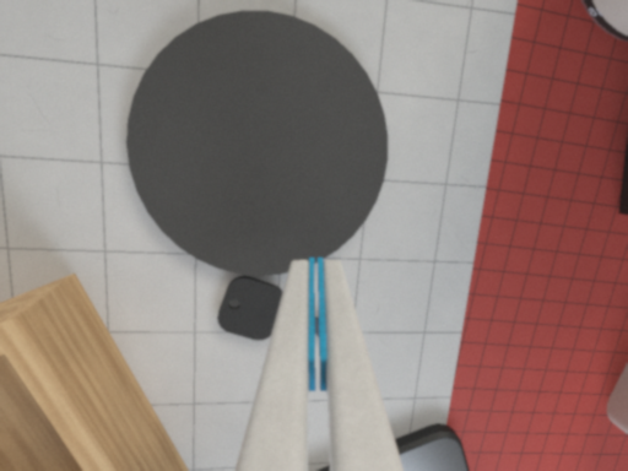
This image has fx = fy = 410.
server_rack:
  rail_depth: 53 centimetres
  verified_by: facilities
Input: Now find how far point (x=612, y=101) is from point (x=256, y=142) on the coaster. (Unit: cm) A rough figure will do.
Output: It's about 14 centimetres.
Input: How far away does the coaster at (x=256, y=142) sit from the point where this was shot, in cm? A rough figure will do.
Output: I'd estimate 13 centimetres.
